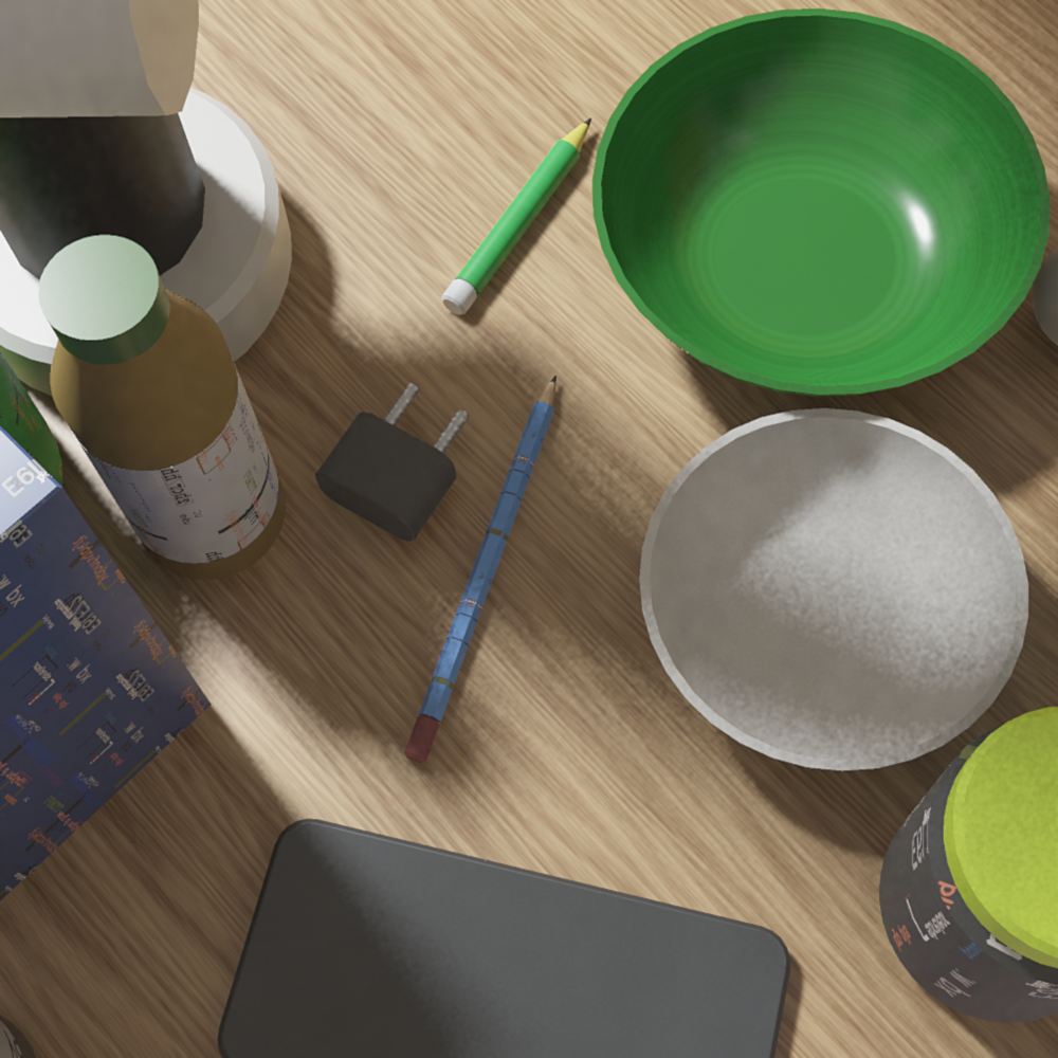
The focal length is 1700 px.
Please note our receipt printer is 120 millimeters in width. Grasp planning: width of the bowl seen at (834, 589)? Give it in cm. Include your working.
Distance ≈ 50.1 cm
Edges: (645, 542), (1023, 636)
Apparent size = √((1023 - 645)² + (636 - 542)²) = 390 px
Real size = distance × apparent size / focal length = 50.1 × 390 / 1700 = 11.5 cm
